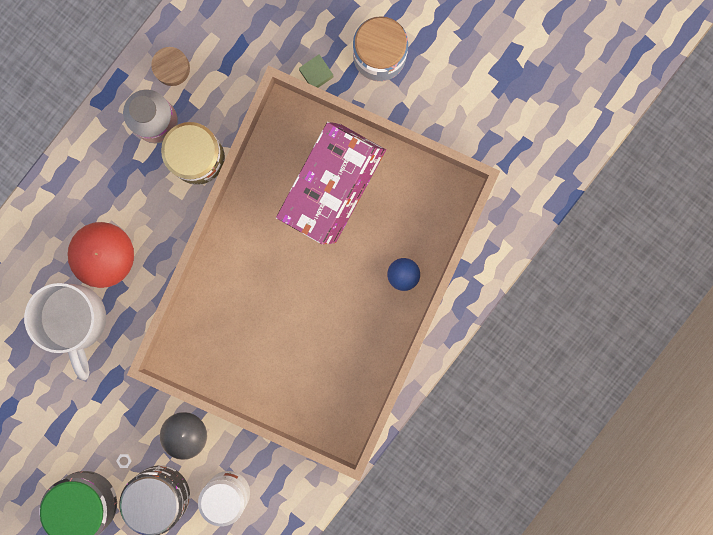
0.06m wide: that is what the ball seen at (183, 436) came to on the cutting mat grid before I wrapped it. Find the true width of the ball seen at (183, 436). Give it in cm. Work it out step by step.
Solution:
Actual size: about 6.0 cm, as given
So the width is 6.0 cm.
